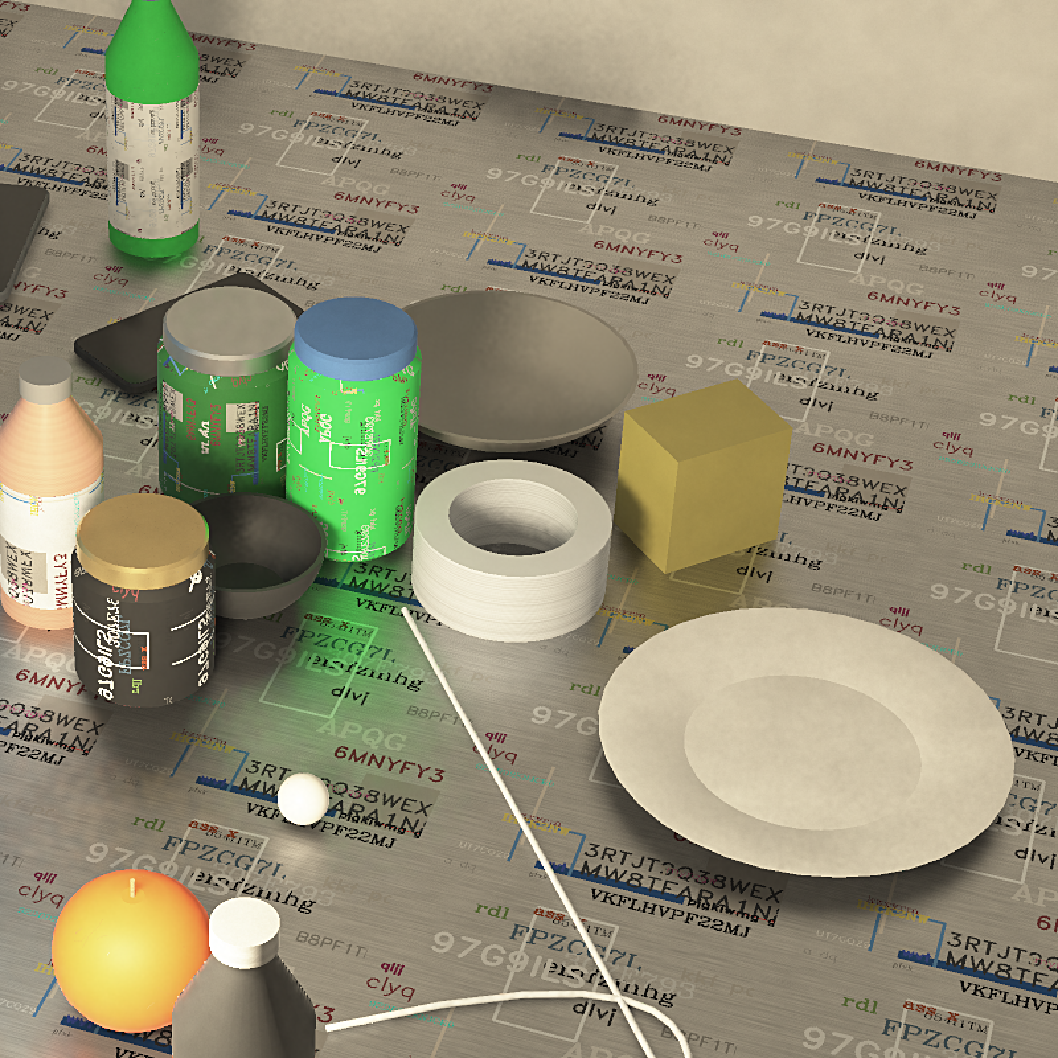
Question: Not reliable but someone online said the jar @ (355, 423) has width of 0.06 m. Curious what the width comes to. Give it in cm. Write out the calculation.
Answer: Depth ≈ 173.1 cm
Opposite edges: (288, 427), (417, 431)
Apparent size = √((417 − 288)² + (431 − 427)²) = 129 px
Focal length ≈ 2950 px
Physical size = depth × apparent size ÷ focal length = 173.1 × 129 ÷ 2950 = 7.6 cm
